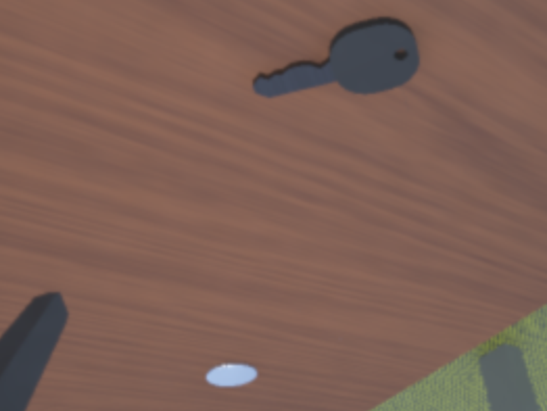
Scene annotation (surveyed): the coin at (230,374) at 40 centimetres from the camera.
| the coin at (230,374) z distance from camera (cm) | 40 |
